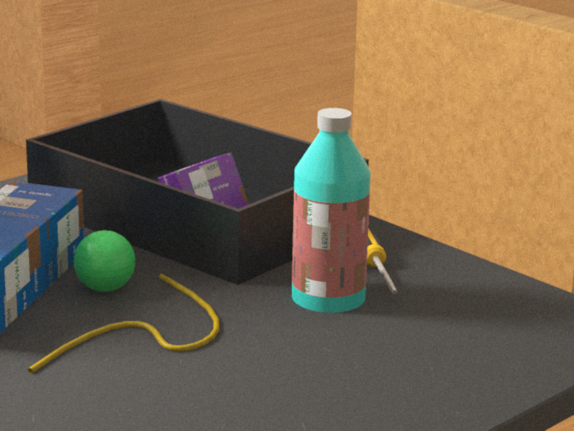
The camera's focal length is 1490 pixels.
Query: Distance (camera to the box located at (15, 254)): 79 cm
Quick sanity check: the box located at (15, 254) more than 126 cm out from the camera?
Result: No.
